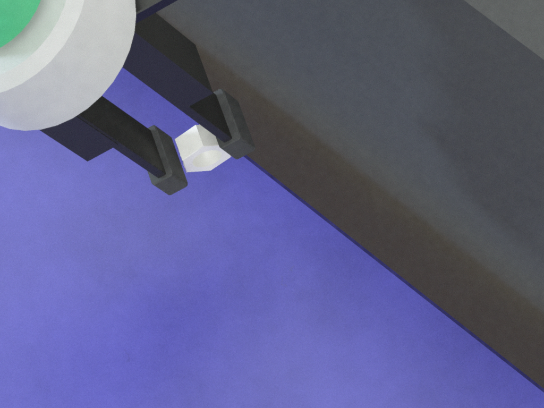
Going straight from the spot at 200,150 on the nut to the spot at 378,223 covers 18 centimetres.
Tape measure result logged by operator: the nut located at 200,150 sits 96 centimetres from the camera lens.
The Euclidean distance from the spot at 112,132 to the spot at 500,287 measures 23 centimetres.
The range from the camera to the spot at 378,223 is 112 centimetres.
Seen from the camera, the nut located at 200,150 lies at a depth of 96 centimetres.
